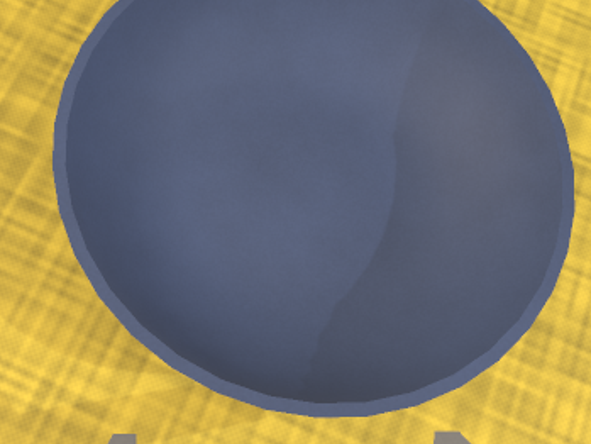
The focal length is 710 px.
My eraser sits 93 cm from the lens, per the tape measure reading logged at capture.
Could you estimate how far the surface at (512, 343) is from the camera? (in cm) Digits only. 16.4
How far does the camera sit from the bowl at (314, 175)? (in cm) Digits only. 19.9
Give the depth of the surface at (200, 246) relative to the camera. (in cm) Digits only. 18.6
